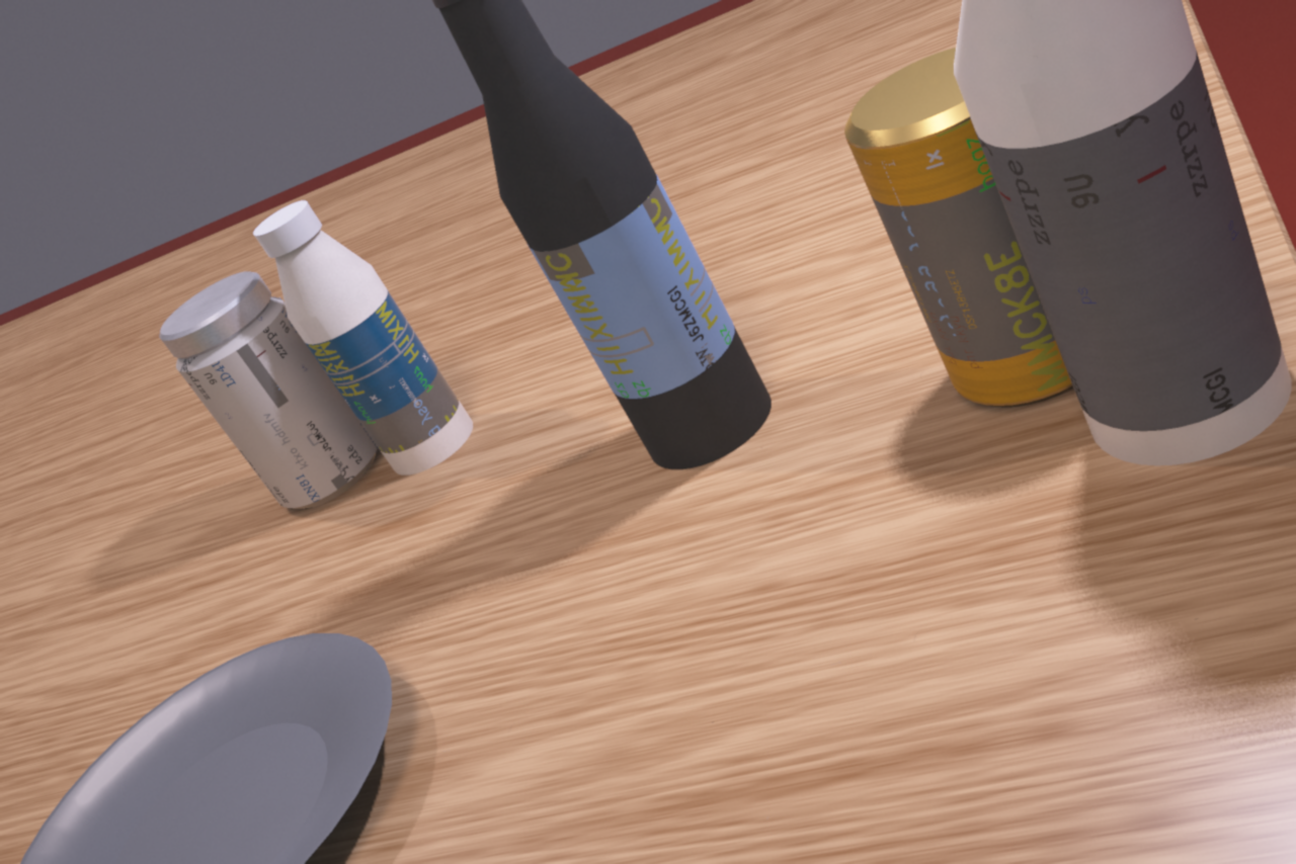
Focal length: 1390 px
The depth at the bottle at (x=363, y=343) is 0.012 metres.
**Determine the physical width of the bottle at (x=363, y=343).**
0.047 metres

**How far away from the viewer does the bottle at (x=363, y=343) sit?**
Roughly 0.684 metres. The 0.012 metres figure must have the wrong number or unit.

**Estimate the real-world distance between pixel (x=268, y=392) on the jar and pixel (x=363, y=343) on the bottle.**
0.062 metres

